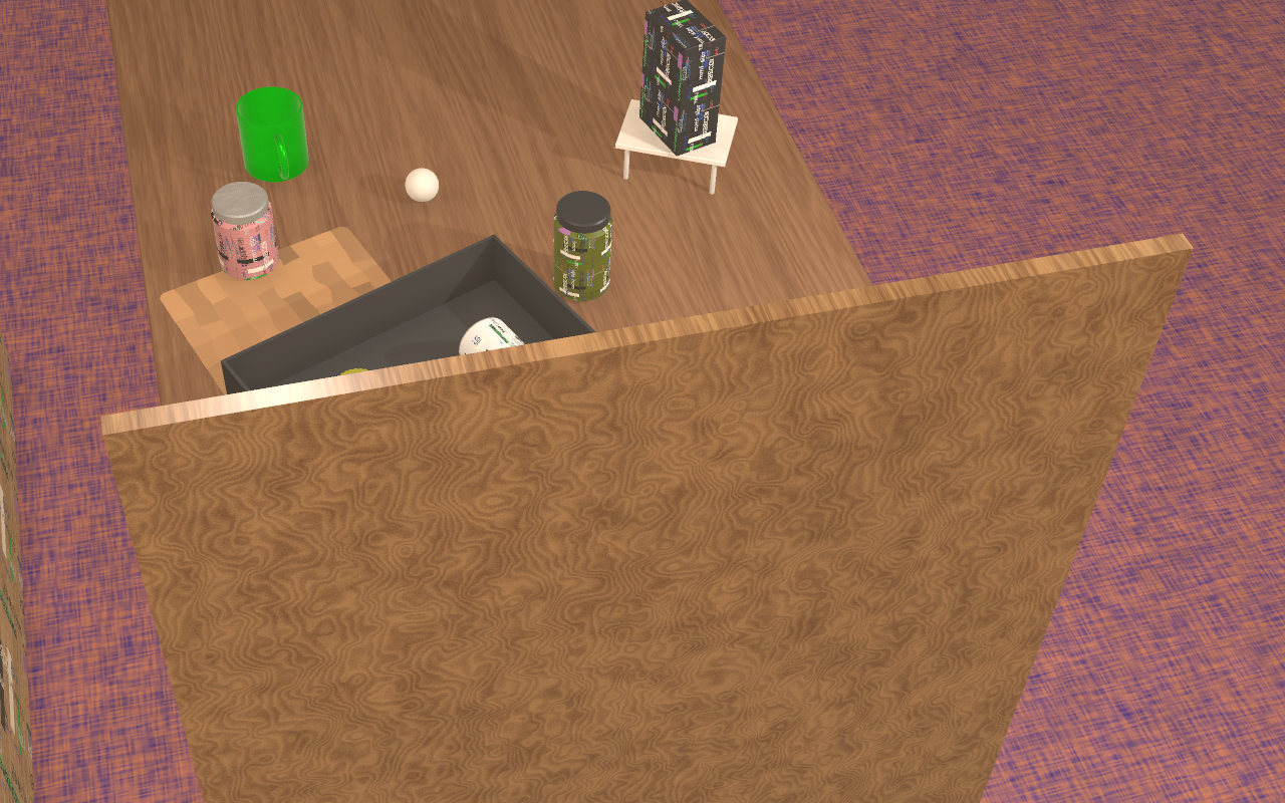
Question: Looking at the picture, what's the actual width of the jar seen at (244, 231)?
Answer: 0.07 metres

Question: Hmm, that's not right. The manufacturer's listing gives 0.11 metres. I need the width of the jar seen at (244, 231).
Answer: 0.11 metres

